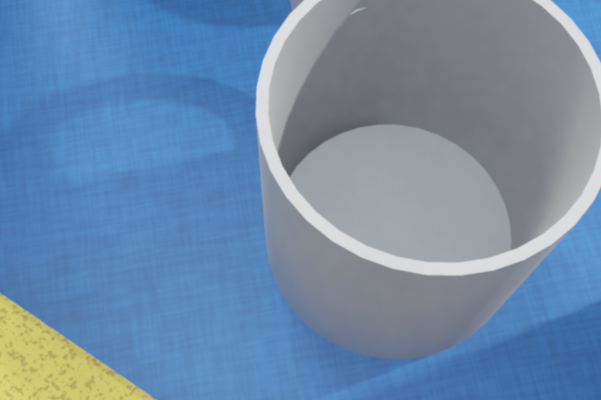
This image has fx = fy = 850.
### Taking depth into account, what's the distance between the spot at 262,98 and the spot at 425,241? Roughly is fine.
roughly 11 cm

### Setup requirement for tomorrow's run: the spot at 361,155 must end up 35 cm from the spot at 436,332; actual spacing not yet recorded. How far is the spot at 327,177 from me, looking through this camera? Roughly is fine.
30 cm from the camera.

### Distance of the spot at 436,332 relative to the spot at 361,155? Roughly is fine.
Roughly 8 cm.

